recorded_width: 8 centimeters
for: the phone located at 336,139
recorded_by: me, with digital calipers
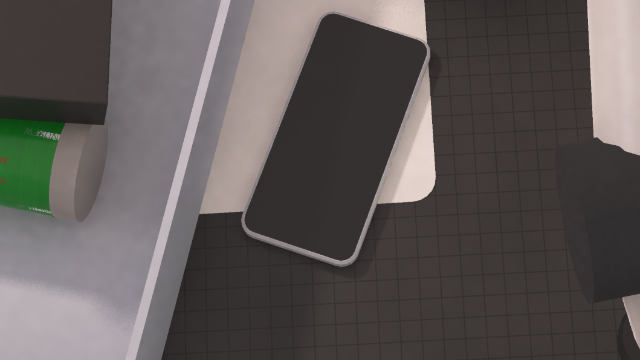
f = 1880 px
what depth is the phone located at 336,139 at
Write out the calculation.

True size = 8.0 cm (given)
Endpoints: (280, 117), (392, 158)
Apparent size = √((392 − 280)² + (158 − 117)²) = 119 px
Depth = focal length × true size ÷ apparent size = 1880 × 8.0 ÷ 119 = 126.4 cm
